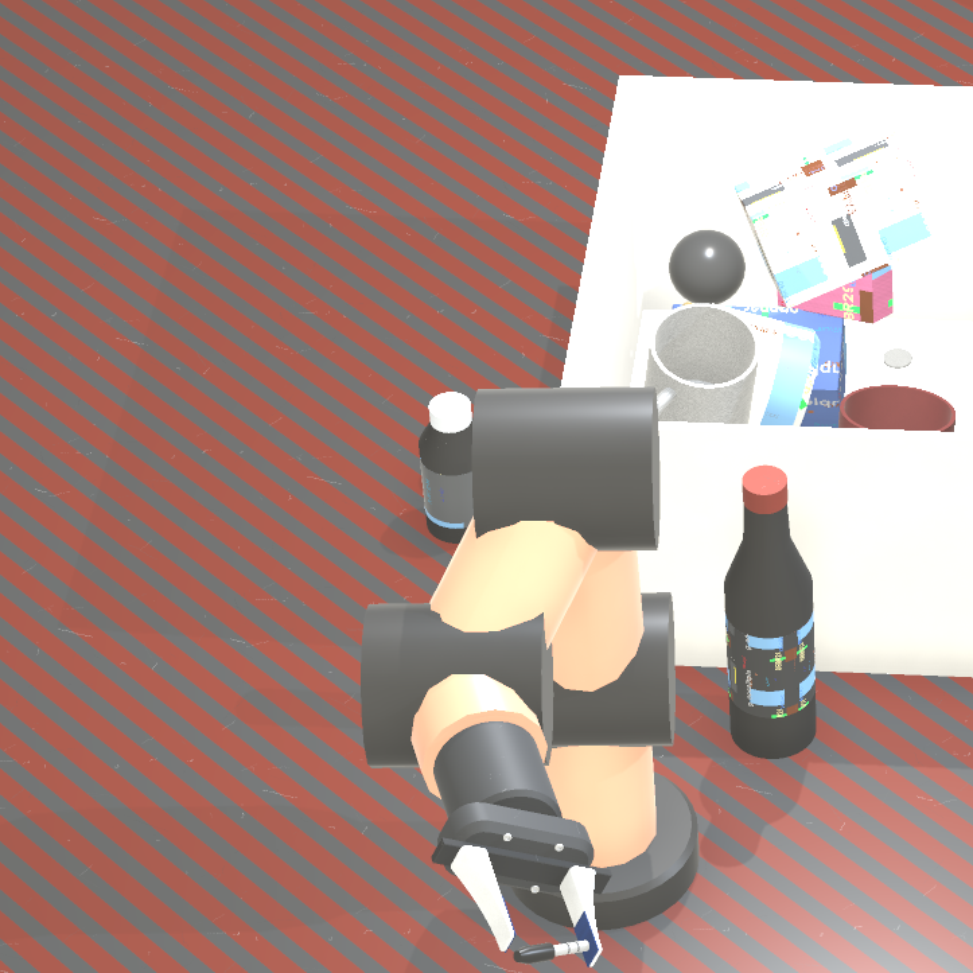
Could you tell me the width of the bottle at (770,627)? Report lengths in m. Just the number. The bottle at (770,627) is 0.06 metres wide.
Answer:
0.06
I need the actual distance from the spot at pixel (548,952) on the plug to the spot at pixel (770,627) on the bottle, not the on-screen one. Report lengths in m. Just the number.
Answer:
0.53
